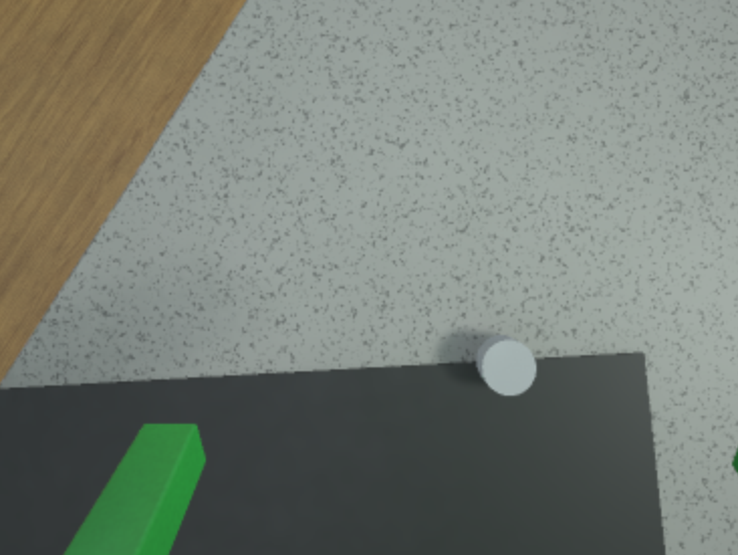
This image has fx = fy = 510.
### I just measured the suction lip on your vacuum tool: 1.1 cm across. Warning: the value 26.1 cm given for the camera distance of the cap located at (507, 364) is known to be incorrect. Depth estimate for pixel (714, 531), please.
22.9 cm.

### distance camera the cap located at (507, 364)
21.4 cm.

